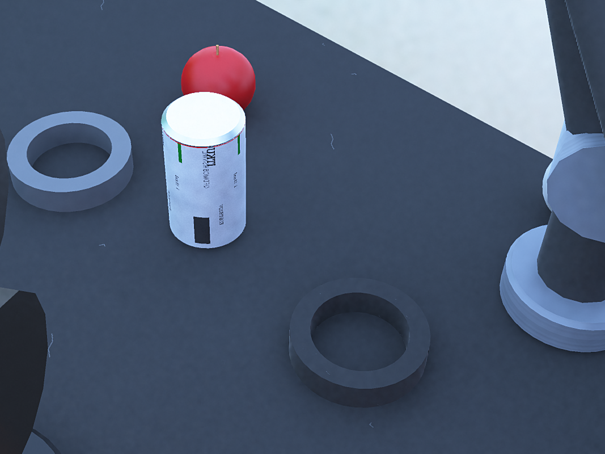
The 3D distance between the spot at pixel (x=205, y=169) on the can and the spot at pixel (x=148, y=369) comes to 0.16 m.
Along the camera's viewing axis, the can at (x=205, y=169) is 0.764 m out.
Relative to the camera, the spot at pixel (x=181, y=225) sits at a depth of 0.818 m.
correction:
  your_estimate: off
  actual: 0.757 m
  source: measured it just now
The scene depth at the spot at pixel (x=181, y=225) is 0.757 m.
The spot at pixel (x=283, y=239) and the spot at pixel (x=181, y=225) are 0.084 m apart.
